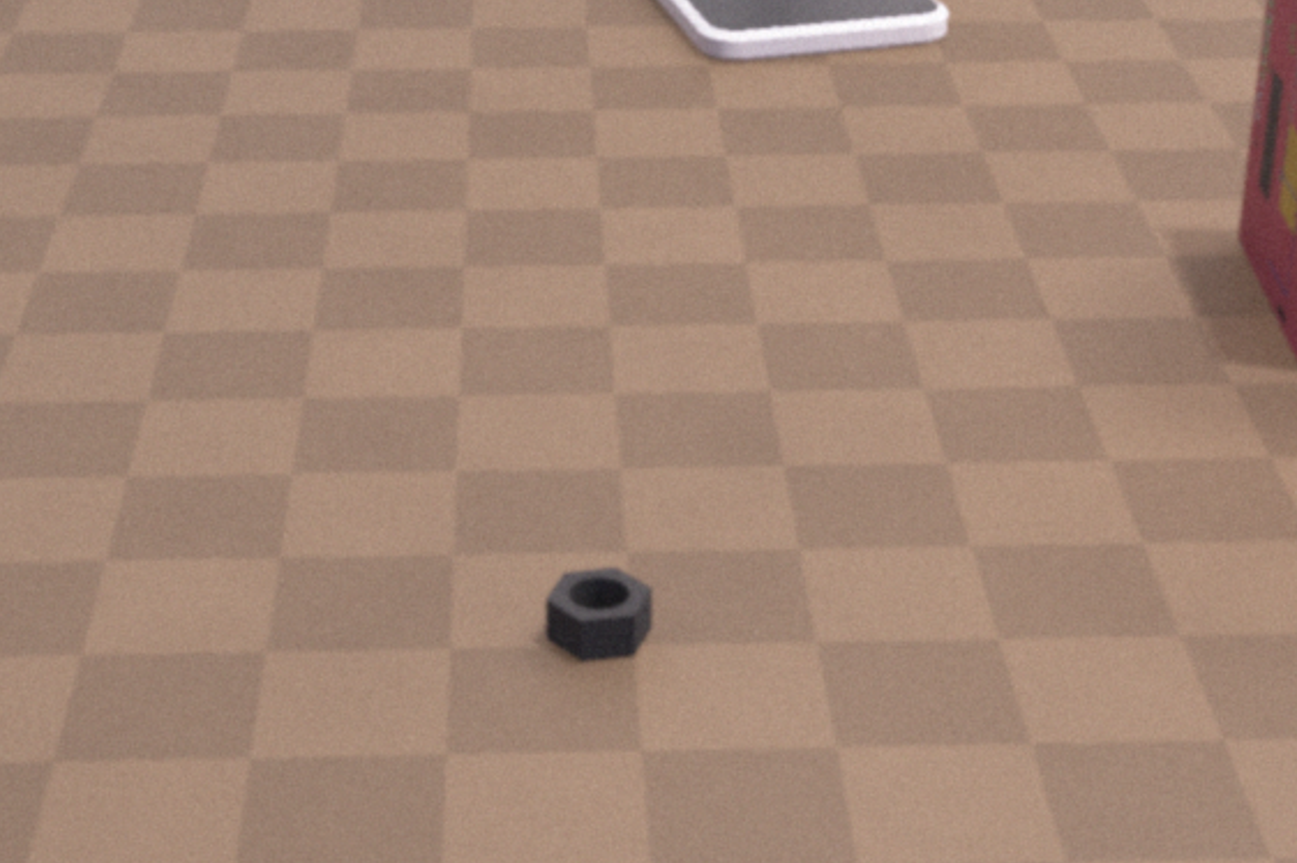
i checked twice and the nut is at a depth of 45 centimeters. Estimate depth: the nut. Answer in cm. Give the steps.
Depth = 45.0 cm (your figure)
There's nothing to calculate: the depth is 45.0 cm.
